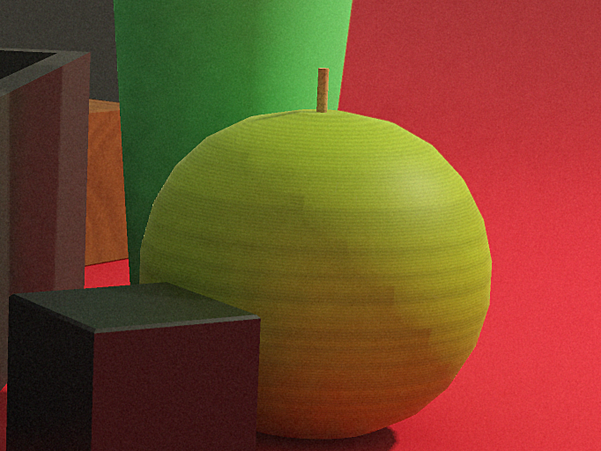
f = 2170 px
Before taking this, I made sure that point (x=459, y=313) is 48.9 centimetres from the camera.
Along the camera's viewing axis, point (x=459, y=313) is 48.9 centimetres out.
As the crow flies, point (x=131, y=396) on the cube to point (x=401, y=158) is 8.9 centimetres.
